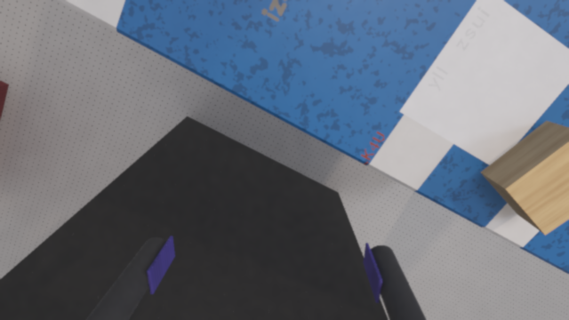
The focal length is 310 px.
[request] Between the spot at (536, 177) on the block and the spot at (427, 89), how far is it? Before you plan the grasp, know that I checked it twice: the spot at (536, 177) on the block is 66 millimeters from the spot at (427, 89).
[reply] Measured point to point, the spot at (536, 177) on the block and the spot at (427, 89) are 66 millimeters apart.
